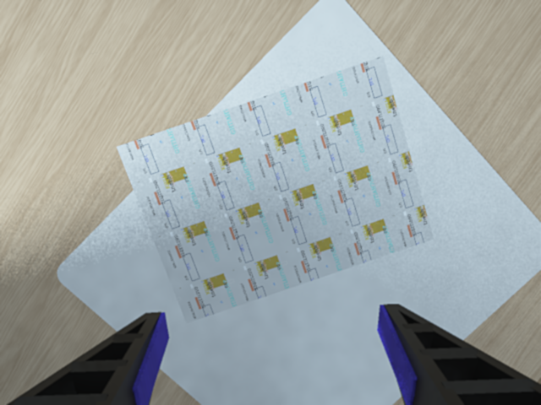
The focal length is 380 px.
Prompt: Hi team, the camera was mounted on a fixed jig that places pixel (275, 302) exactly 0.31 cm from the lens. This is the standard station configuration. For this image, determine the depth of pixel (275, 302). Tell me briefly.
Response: That 0.31 cm doesn't fit this picture. I'd estimate 43.2 cm.

